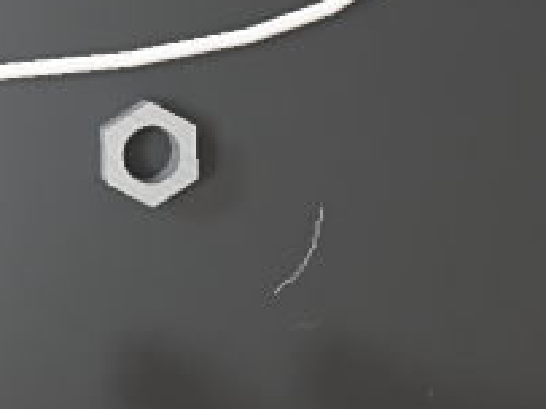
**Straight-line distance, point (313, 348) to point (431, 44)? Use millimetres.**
73 mm.

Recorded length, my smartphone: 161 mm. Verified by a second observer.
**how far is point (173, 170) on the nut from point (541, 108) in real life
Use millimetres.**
86 mm.

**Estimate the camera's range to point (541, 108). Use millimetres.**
250 mm.

